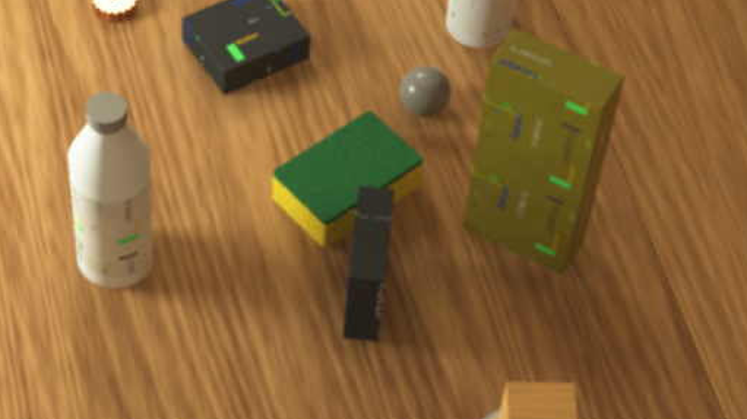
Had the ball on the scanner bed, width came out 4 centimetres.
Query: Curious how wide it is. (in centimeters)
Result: Width-wise, the ball comes in at 4 centimetres.
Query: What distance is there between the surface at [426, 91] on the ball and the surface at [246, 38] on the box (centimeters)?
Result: The Euclidean distance from the surface at [426, 91] on the ball to the surface at [246, 38] on the box measures 16 centimetres.
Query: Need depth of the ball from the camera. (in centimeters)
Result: The ball sits 169 centimetres from the camera.
